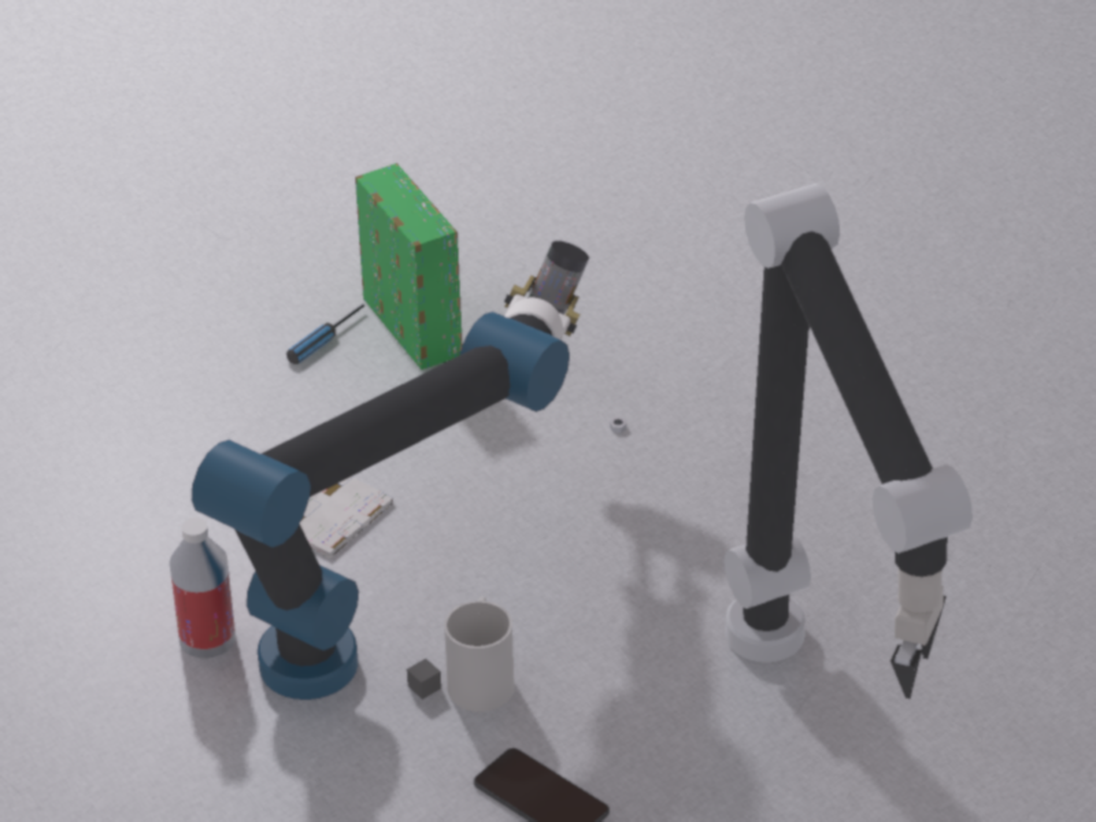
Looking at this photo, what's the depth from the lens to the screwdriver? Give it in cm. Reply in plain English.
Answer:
It's 435 centimeters away.
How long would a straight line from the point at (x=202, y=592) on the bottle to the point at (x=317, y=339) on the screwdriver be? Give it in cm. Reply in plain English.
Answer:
It comes to 58 centimeters.
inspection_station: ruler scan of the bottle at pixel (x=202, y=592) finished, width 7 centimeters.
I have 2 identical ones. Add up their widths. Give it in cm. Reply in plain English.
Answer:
That would be 14 centimeters.
